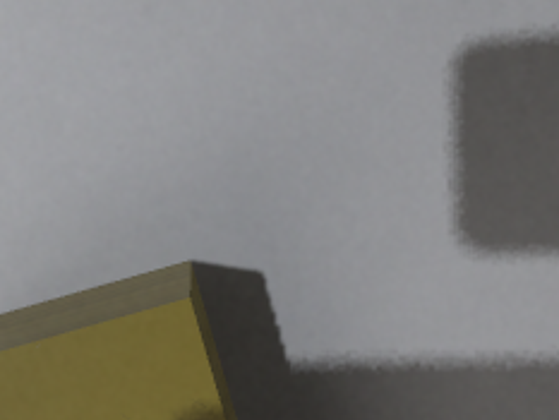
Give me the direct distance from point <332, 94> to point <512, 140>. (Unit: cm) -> That's roughly 2.4 cm.
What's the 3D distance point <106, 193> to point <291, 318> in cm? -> ~2.9 cm
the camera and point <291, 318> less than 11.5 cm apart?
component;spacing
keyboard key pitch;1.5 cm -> No
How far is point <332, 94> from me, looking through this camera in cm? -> That's 13.3 cm.
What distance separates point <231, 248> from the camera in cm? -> 13.4 cm.
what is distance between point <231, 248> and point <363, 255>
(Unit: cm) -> approx 1.7 cm
